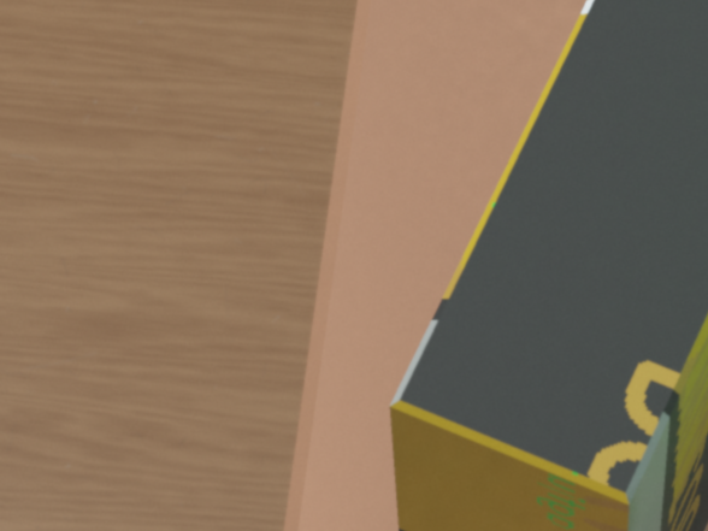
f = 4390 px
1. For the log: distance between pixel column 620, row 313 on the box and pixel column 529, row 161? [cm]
2.1
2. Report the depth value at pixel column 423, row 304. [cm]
56.3
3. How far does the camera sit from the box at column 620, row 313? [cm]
47.5
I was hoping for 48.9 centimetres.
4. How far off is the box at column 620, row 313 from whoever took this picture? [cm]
47.5
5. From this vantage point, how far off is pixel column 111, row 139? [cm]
137.9
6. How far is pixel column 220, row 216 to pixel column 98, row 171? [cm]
4.2
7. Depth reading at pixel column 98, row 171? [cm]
137.5
